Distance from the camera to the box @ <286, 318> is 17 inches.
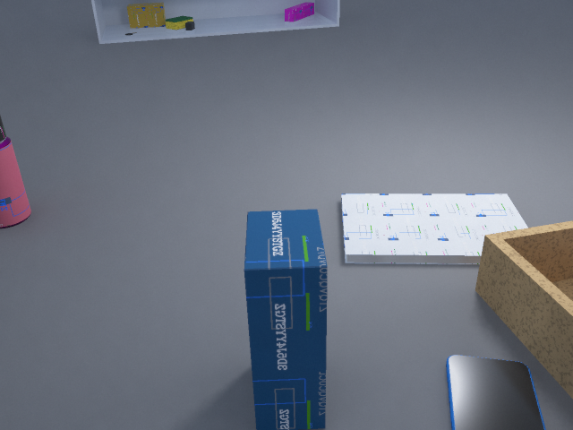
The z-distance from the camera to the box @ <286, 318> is 17 inches.
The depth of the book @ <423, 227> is 30.3 inches.
